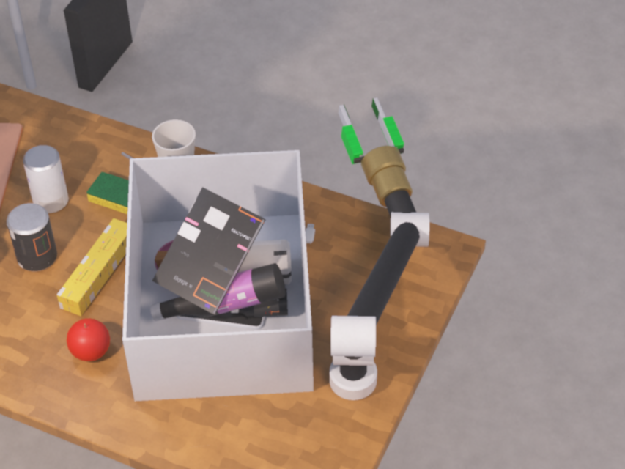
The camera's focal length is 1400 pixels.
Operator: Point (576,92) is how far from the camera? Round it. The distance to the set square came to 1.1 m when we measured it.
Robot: 3.9 m
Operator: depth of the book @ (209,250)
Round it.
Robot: 2.4 m
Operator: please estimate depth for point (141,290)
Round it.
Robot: 2.5 m
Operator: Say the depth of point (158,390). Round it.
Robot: 2.3 m
